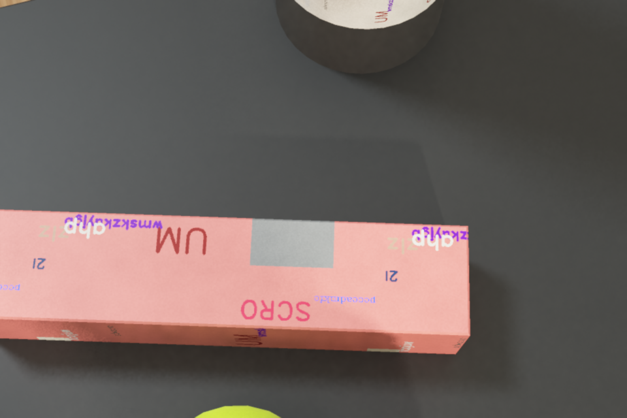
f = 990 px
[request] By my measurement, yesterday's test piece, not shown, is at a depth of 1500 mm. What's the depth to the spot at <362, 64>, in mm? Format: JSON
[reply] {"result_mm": 431}
